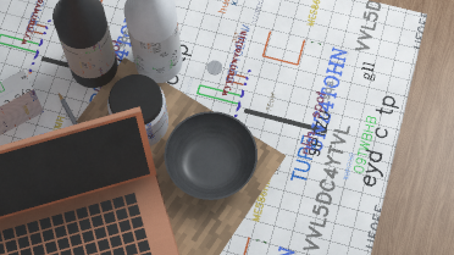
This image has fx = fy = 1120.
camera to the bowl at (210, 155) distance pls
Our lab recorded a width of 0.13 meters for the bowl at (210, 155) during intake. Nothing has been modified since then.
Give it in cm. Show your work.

Real size = 13.0 cm, as given
Edges: (165, 155), (256, 155)
Size in pixels = 256 − 165 = 91 px
Distance = focal length × real size ÷ size in pixels = 1120 × 13.0 ÷ 91 = 160.0 cm
